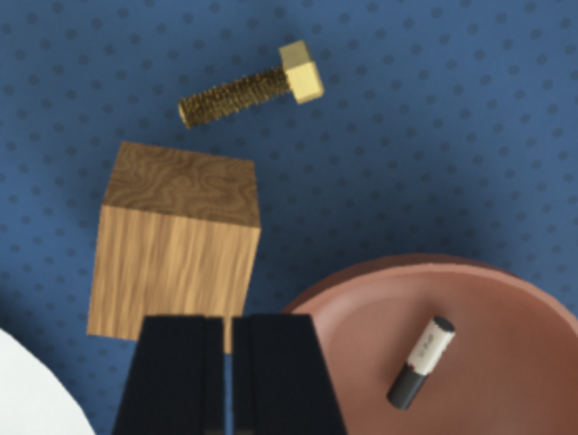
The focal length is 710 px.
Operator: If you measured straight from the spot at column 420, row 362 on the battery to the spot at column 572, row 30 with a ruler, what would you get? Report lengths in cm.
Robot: 14 cm
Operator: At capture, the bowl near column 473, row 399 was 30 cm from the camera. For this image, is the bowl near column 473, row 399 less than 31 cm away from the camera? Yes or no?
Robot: yes
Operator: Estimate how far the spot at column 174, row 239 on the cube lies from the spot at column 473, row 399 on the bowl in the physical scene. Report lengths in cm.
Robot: 16 cm
